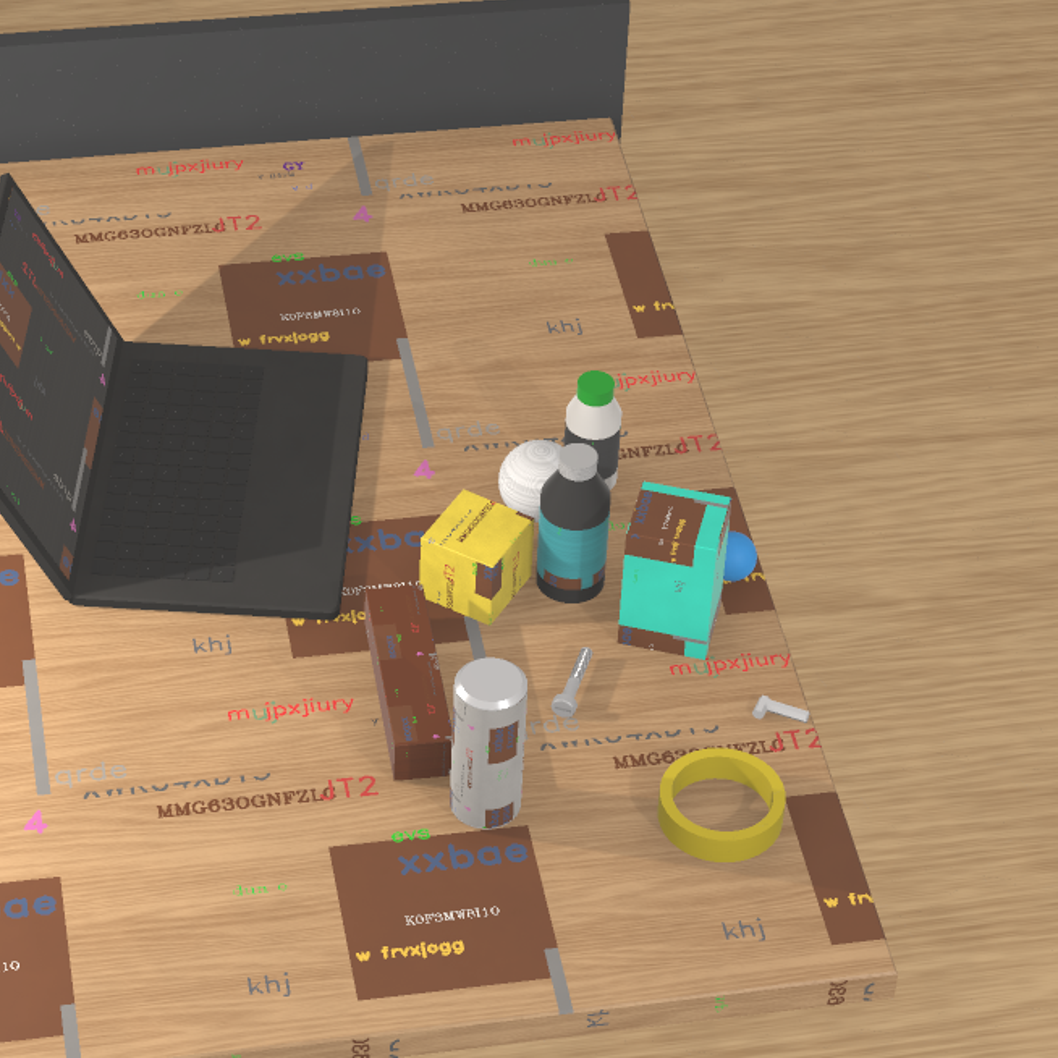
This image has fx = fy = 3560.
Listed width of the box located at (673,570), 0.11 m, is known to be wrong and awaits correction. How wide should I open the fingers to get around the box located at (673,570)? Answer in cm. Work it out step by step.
Depth ≈ 273.2 cm
Opposite edges: (624, 561), (722, 579)
Apparent span = √((722 − 624)² + (579 − 561)²) = 100 px
Physical span = depth × apparent span ÷ focal length = 273.2 × 100 ÷ 3560 = 7.7 cm
